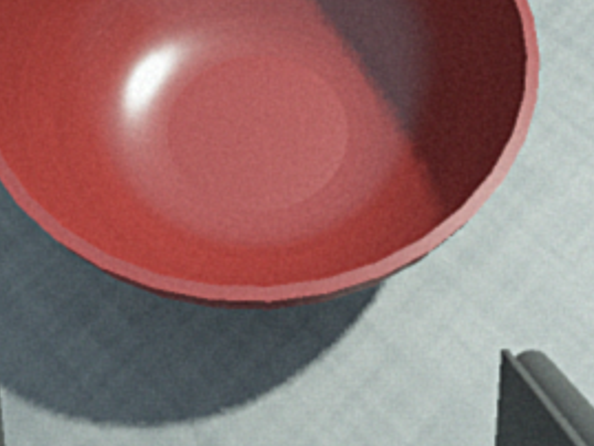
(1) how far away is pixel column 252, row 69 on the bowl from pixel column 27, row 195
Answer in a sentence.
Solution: Between pixel column 252, row 69 on the bowl and pixel column 27, row 195, the distance is 3.7 inches.
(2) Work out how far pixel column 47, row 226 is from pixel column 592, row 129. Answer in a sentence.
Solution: The direct distance between pixel column 47, row 226 and pixel column 592, row 129 works out to 6.5 inches.
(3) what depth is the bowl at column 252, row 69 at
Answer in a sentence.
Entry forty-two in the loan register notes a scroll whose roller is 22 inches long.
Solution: The depth at the bowl at column 252, row 69 is 9.1 inches.
